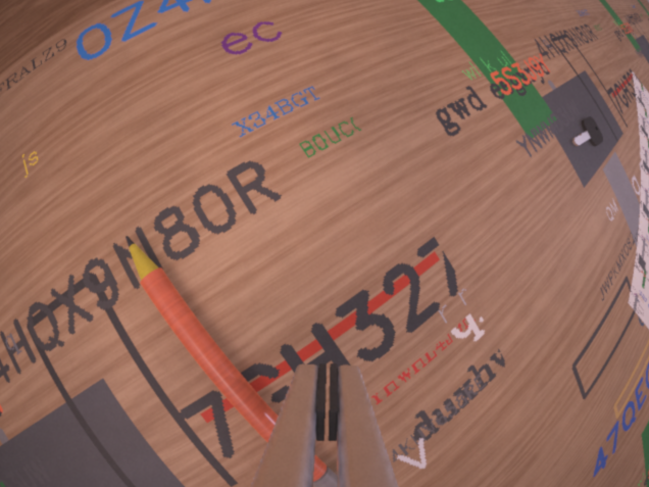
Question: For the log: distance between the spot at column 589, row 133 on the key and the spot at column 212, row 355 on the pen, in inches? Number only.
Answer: 10.6

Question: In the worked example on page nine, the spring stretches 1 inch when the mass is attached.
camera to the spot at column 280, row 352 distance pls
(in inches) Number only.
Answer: 4.8

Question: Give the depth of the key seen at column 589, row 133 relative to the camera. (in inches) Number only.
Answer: 7.1

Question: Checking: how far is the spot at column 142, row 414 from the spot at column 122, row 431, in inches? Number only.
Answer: 0.5

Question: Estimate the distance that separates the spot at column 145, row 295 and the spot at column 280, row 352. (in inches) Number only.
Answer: 2.2

